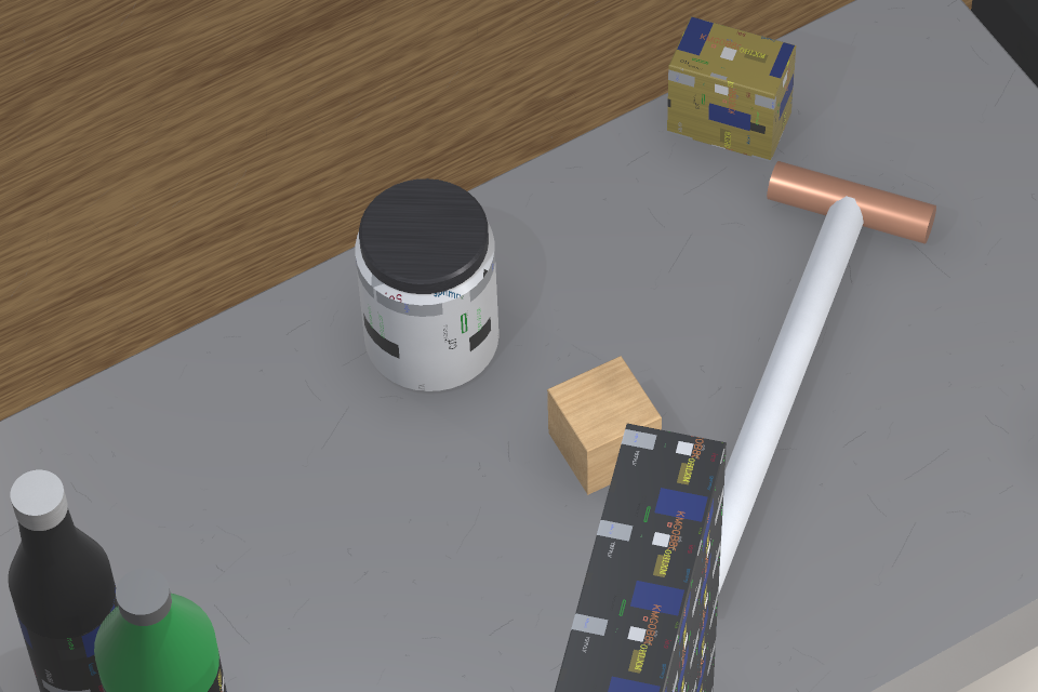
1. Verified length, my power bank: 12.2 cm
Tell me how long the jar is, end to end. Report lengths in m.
0.14 m.
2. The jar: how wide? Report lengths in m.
0.09 m.
